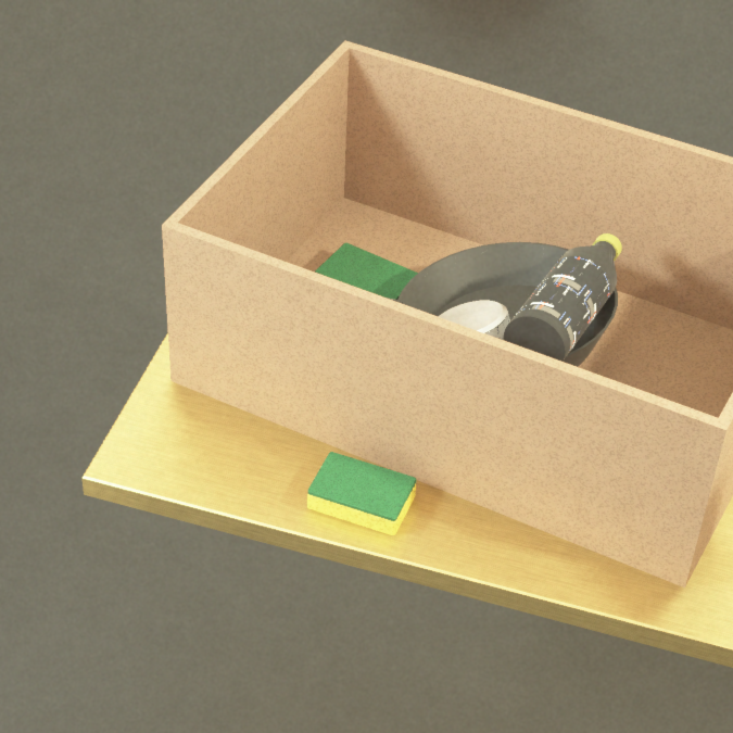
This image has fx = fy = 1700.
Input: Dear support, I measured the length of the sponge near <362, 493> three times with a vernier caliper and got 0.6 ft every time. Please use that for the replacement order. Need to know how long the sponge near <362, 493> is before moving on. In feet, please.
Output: 0.6
